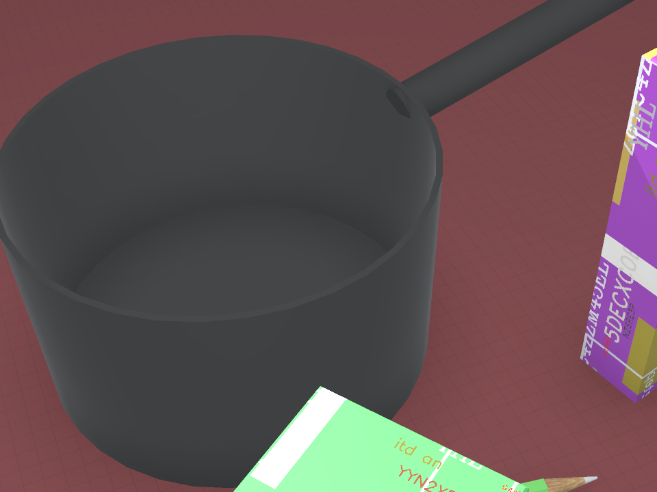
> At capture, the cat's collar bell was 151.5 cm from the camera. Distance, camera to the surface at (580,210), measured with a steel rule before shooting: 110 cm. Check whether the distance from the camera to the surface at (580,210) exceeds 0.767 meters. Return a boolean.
True
